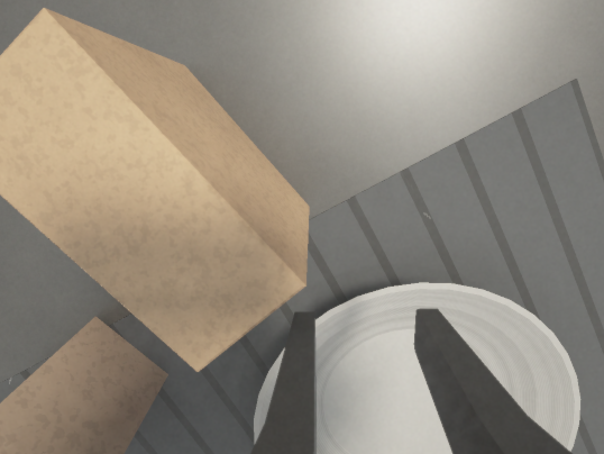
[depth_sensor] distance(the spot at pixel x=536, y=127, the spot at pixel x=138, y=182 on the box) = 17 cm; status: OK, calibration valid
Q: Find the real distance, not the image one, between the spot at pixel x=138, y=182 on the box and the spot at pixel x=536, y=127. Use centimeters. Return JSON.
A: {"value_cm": 17}
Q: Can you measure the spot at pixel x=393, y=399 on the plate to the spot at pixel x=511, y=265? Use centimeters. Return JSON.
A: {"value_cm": 9.6}
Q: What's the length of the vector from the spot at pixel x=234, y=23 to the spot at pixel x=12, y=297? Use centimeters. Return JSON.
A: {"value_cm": 17.5}
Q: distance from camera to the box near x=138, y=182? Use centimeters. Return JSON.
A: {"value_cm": 8.9}
